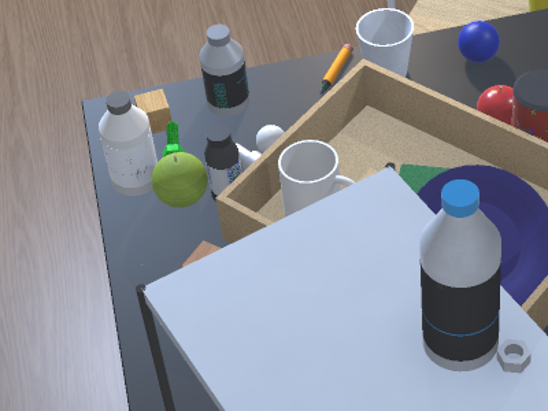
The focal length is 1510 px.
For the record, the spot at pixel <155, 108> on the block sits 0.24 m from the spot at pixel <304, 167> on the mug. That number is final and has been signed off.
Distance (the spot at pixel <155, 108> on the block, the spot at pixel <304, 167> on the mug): 0.24 m
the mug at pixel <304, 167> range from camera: 1.91 m
